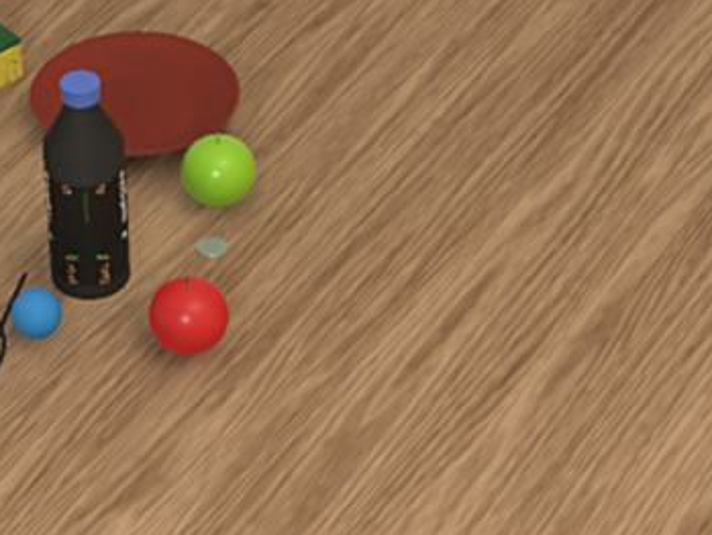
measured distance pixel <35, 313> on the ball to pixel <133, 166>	0.8 ft
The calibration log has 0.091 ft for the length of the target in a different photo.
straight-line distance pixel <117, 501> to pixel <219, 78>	1.7 ft
